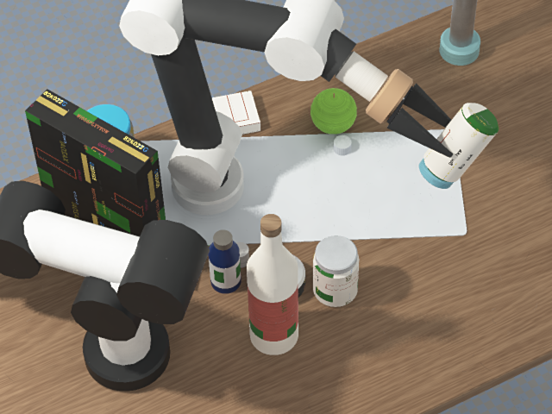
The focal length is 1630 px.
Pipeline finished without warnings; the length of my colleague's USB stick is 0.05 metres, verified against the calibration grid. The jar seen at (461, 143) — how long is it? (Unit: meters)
0.14
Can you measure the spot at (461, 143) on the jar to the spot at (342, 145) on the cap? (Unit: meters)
0.4
